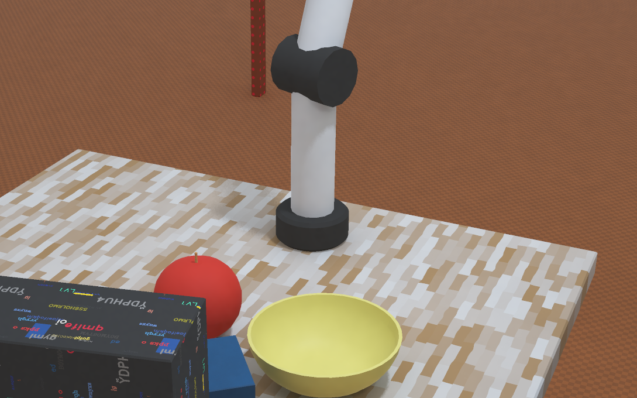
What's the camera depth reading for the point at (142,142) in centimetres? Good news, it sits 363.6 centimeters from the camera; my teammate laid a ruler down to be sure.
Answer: 363.6 cm
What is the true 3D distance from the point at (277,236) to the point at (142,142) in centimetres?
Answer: 232.2 cm
